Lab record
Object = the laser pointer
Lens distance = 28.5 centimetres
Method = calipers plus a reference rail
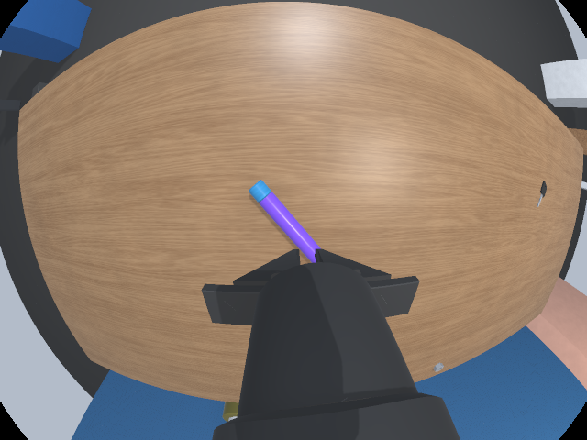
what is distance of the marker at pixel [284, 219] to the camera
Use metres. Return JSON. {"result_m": 0.183}
